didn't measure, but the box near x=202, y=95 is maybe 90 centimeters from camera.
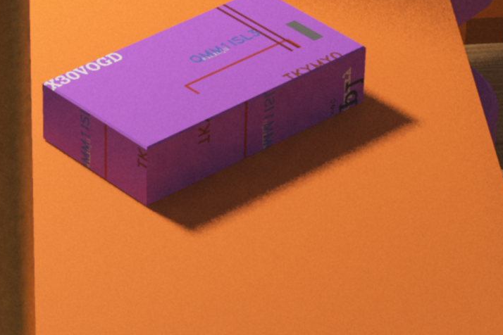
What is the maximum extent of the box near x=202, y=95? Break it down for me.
Distance from the camera ≈ 112.5 cm
Edges: (69, 155), (345, 35)
Size in the image = √((345 - 69)² + (155 - 35)²) = 301 px
Focal length ≈ 2820 px
True size = distance from the camera · size in the image / focal length = 112.5 · 301 / 2820 = 12.0 cm
